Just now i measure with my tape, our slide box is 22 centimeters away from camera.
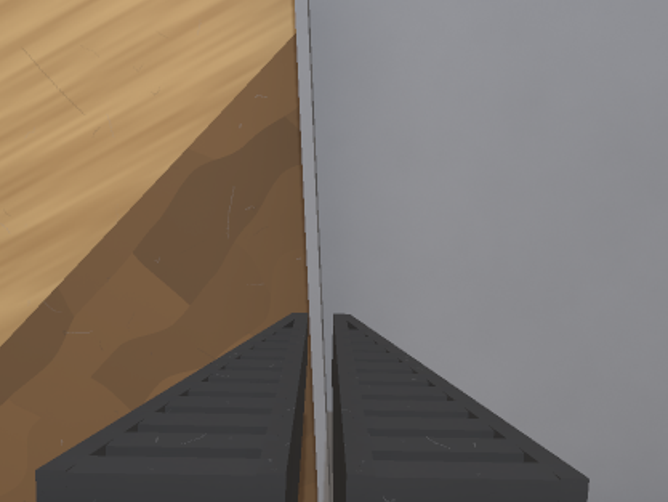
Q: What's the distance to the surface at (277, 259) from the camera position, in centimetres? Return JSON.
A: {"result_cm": 22.2}
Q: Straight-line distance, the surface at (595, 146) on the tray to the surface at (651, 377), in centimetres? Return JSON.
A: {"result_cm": 9.5}
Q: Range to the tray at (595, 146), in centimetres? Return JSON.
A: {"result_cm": 21.1}
